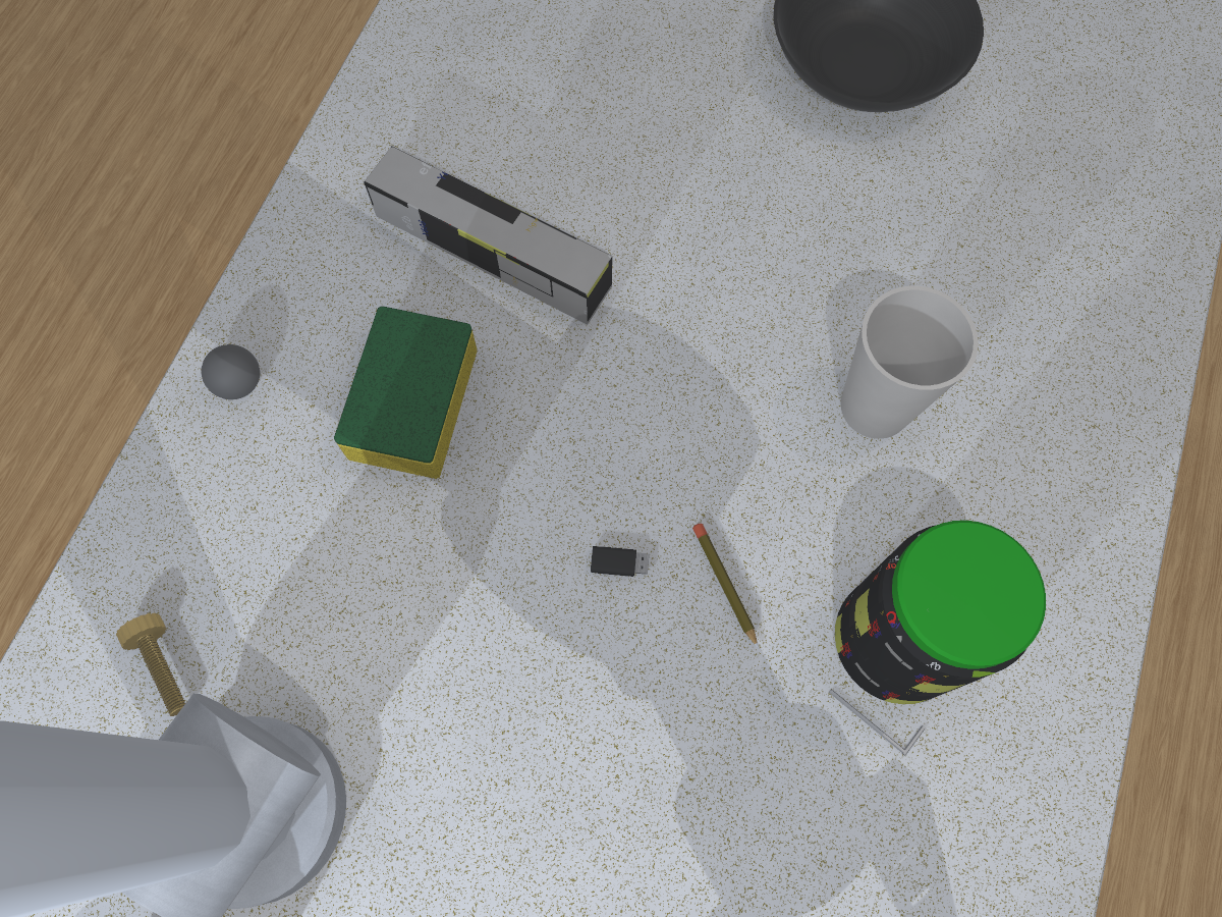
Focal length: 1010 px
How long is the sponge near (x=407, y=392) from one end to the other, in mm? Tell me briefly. Somewhere around 112 mm.
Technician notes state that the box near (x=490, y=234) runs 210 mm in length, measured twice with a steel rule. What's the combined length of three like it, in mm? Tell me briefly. It works out to 630 mm.
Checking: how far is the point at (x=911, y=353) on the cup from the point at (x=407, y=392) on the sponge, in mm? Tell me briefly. Straight line: 375 mm.
